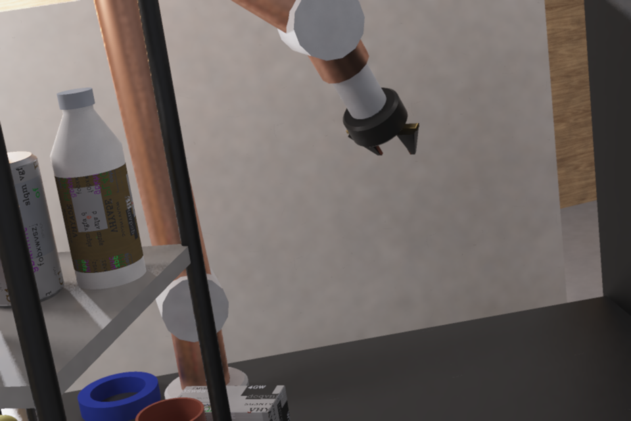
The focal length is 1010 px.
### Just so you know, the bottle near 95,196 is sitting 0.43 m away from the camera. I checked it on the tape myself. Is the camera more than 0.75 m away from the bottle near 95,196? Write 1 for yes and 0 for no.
0

